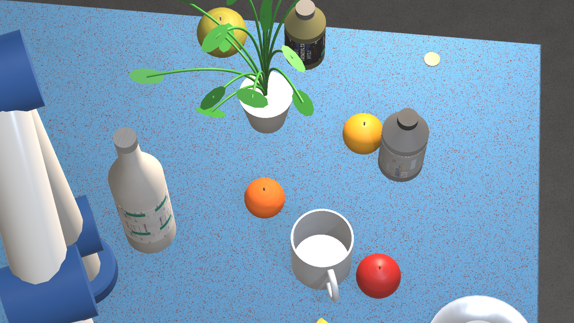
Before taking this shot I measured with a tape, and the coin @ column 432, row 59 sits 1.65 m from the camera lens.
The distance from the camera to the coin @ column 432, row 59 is 1.65 m.
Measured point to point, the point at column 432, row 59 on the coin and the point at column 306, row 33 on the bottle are 0.19 m apart.
